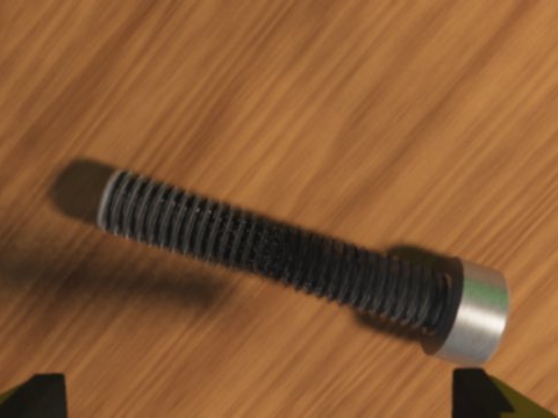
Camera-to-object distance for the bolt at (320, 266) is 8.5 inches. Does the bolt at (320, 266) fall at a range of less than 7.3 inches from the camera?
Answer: no
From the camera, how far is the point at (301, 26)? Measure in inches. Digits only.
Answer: 9.1
